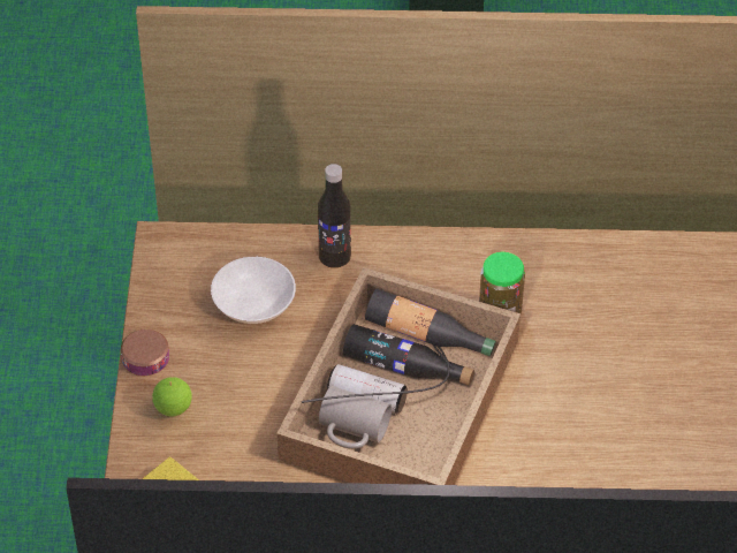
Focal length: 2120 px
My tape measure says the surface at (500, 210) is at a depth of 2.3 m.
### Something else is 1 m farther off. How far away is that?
3.3 m

